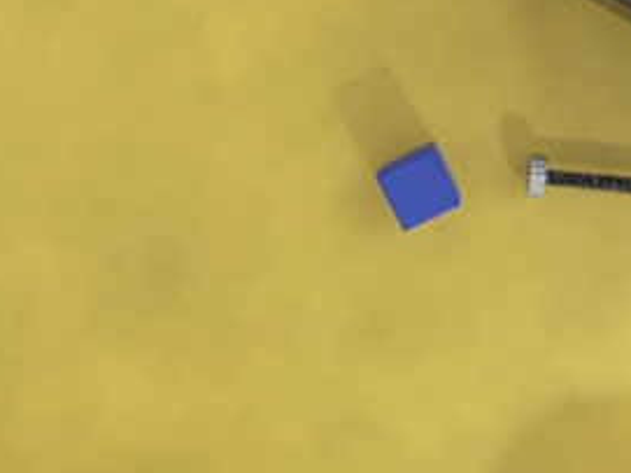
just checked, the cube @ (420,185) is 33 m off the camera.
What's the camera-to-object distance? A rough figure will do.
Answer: That 33 m doesn't fit this picture. I'd estimate 33 cm.
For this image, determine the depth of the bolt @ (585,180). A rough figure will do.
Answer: 33 cm
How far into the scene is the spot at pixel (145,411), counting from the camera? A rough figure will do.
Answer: 38 cm
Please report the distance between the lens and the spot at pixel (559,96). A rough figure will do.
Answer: 33 cm
